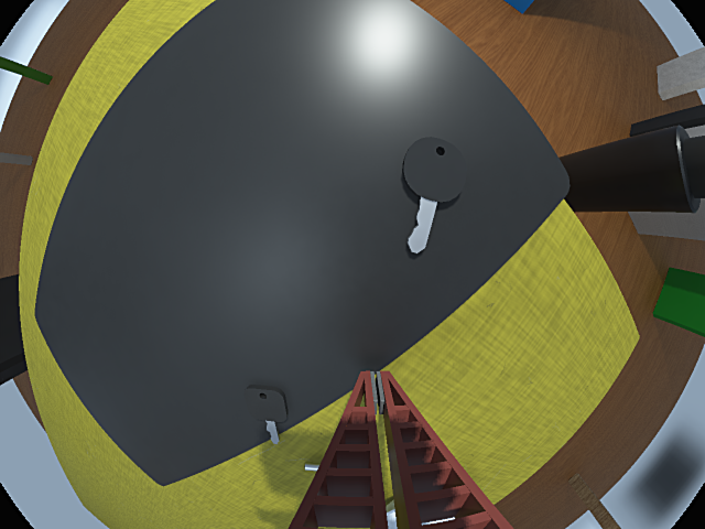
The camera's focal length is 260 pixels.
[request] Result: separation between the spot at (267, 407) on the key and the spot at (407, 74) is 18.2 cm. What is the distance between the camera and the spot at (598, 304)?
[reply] The depth is 11.4 cm.
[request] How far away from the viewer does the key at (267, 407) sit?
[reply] 11.8 cm from the camera.
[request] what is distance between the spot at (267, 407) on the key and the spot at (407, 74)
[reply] The answer is 18.2 cm.
